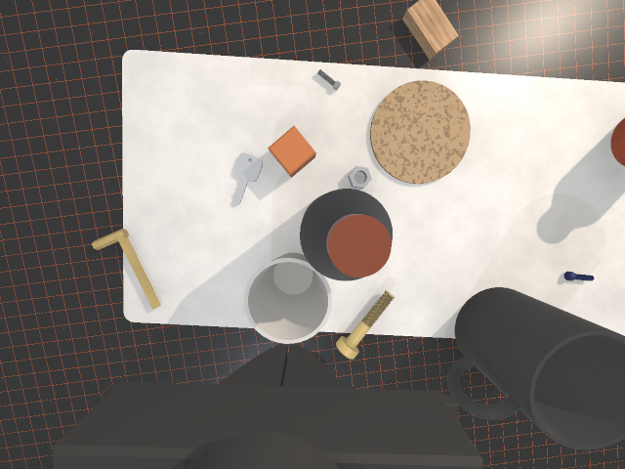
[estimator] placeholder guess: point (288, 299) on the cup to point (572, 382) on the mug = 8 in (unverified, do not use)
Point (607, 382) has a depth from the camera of 9 in.
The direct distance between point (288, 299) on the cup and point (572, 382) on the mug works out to 10 in.
